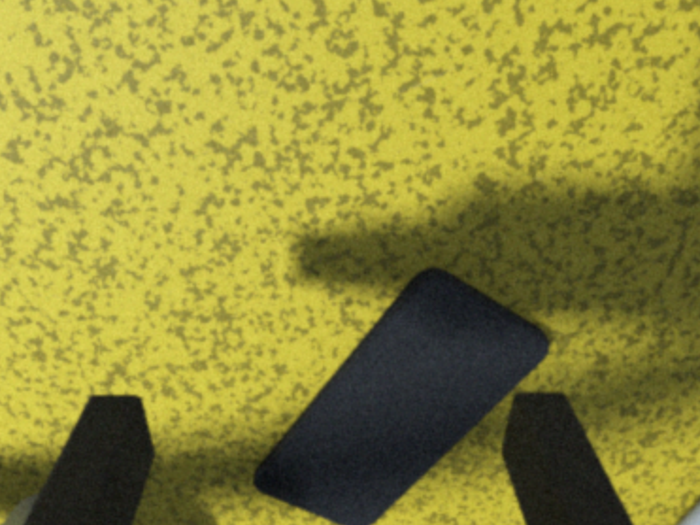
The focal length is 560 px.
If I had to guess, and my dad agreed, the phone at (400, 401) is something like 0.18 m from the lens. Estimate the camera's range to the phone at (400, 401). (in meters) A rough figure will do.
0.26
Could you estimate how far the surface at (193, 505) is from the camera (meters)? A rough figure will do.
0.29
